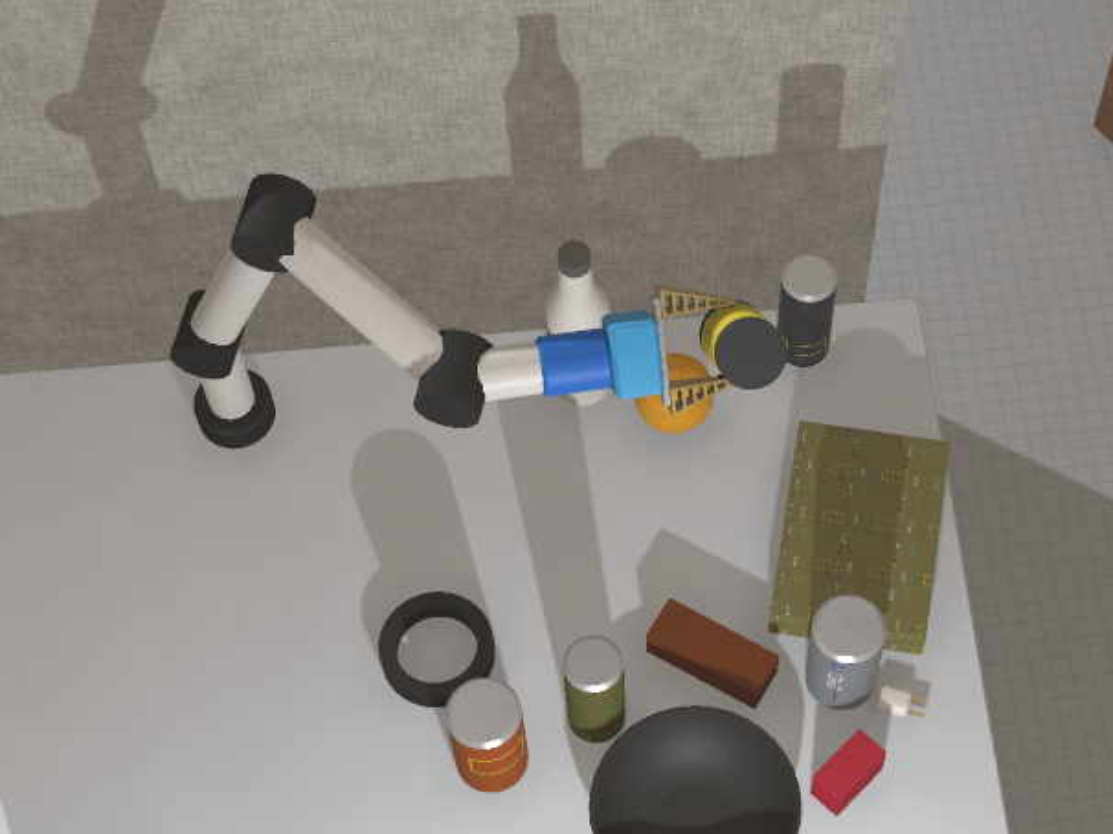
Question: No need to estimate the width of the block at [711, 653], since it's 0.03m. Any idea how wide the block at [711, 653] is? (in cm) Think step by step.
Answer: True size ~ 3.0 cm (your figure)
No estimate is needed, so the answer is 3.0 cm.
